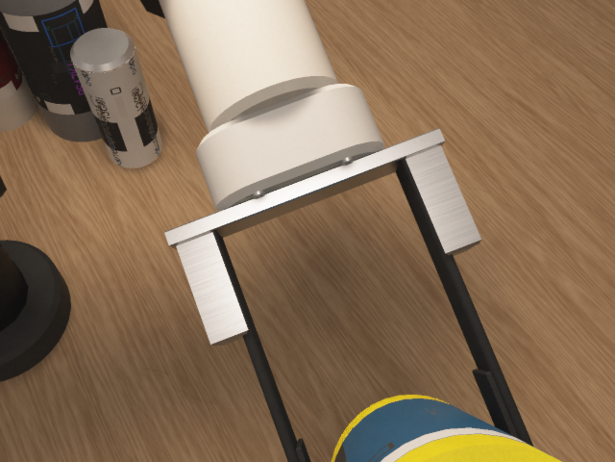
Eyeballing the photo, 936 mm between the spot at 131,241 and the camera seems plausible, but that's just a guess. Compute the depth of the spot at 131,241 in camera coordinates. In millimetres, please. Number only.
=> 592
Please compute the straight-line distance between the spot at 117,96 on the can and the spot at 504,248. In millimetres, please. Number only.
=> 366
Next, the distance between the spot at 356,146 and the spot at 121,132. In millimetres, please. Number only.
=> 408
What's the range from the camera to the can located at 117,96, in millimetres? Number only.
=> 552
